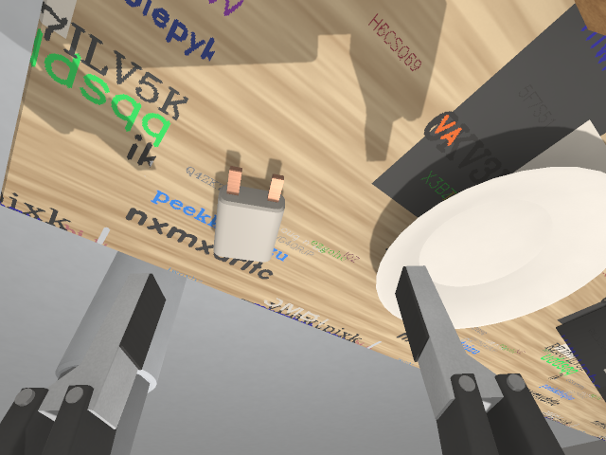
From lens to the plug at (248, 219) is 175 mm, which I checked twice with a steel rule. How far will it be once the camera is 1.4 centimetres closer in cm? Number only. 16.1
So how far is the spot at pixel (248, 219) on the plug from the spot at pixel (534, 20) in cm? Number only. 15.5
